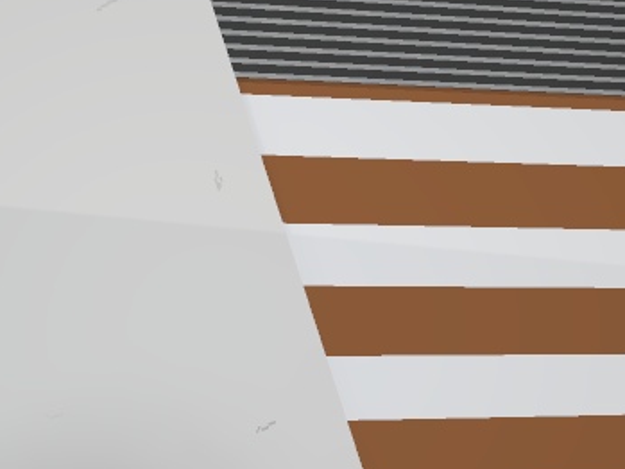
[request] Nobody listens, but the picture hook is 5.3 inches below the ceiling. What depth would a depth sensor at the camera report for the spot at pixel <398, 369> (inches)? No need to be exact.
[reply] Approx. 7 inches
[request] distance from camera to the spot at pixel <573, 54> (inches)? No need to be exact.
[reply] Approx. 50 inches
